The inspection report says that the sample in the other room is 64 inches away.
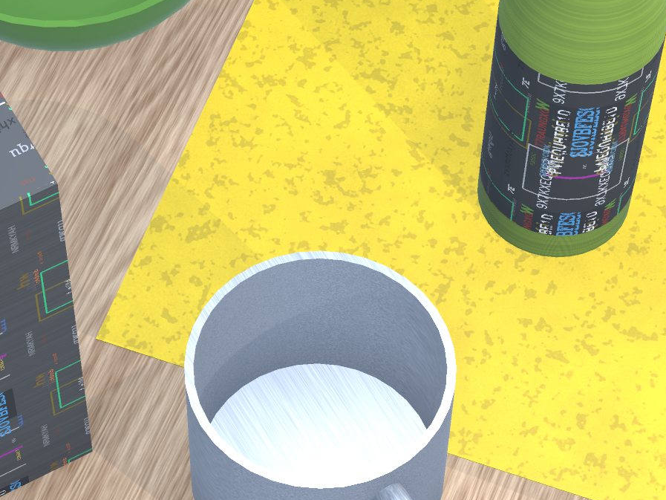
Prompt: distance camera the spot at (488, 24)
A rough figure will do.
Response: 40 inches

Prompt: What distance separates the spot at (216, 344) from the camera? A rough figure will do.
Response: 35 inches

